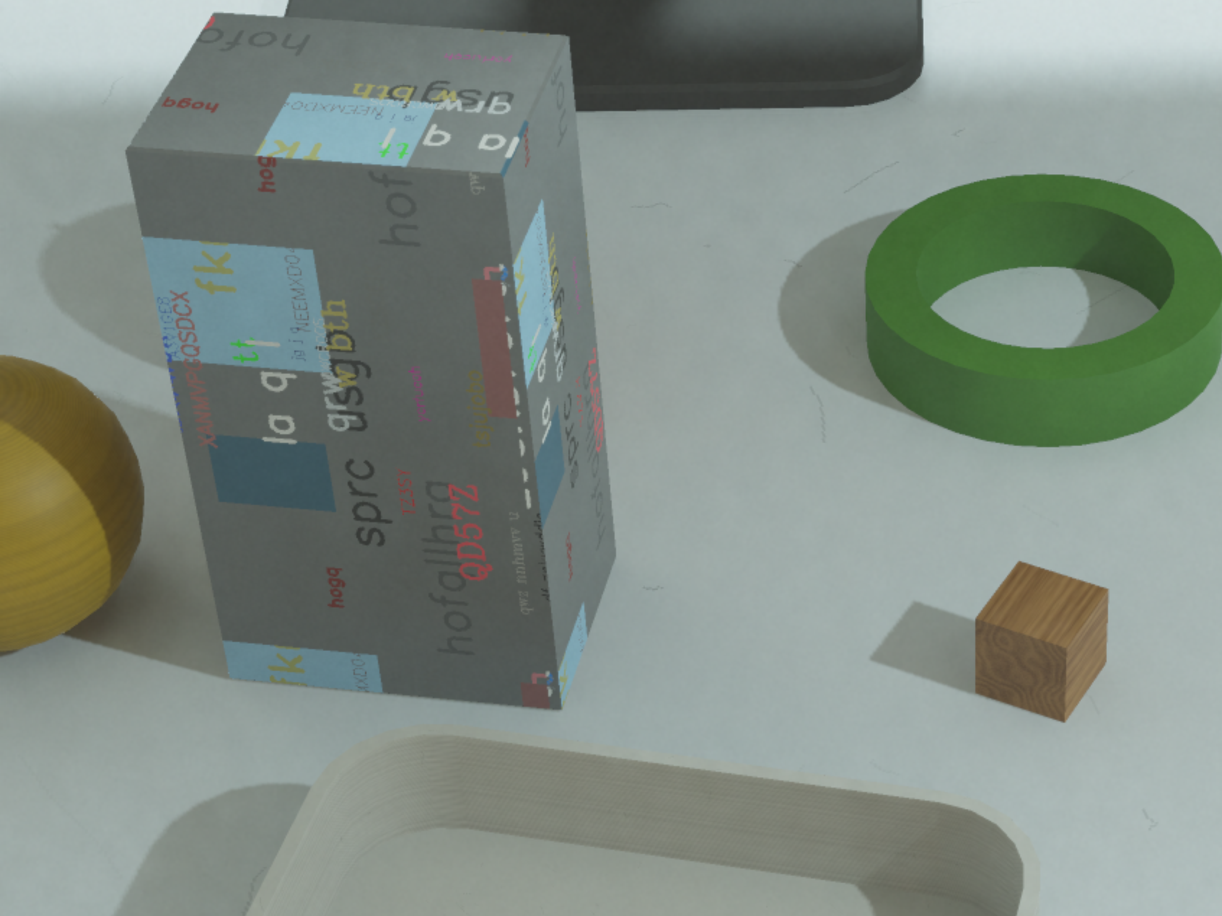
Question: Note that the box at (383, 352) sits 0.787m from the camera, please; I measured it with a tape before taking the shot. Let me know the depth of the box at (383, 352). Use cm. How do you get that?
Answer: Distance ~ 78.7 cm (as stated)
Answer: 78.7 cm
